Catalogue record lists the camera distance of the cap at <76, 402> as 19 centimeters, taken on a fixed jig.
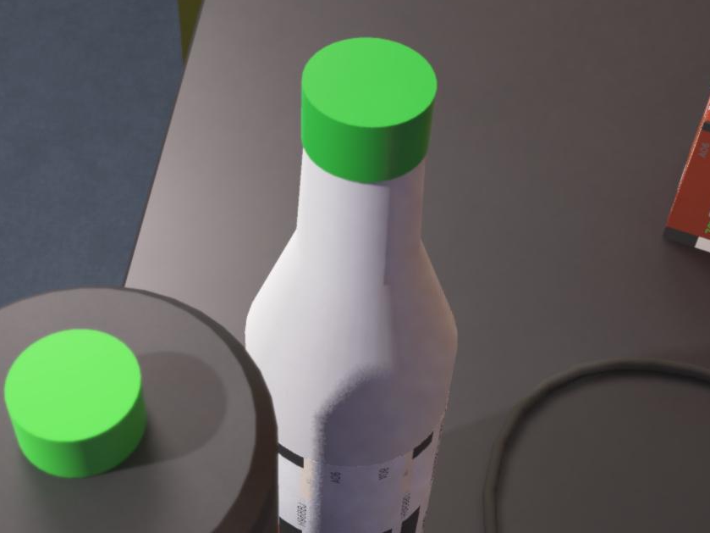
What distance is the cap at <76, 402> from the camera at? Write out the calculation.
Depth ~ 19.0 cm (as stated)
There's nothing to calculate: the depth is 19.0 cm.
